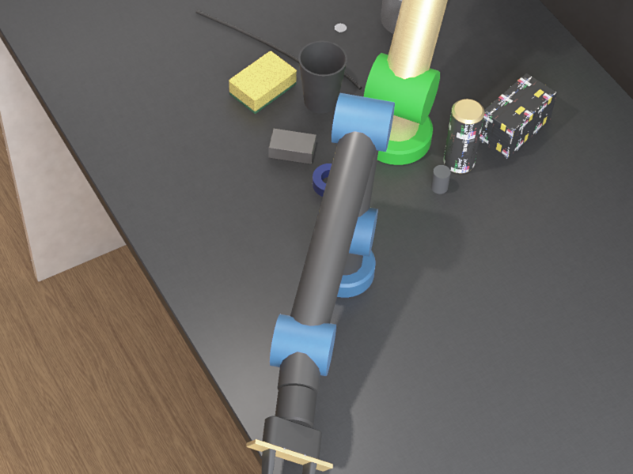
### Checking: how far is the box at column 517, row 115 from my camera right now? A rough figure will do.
2.3 meters

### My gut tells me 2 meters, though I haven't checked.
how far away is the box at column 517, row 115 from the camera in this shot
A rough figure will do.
2.3 meters

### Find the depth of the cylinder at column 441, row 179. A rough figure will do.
2.3 meters

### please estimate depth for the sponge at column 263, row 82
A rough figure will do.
2.4 meters

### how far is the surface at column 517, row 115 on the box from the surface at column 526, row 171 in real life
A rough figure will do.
0.1 meters

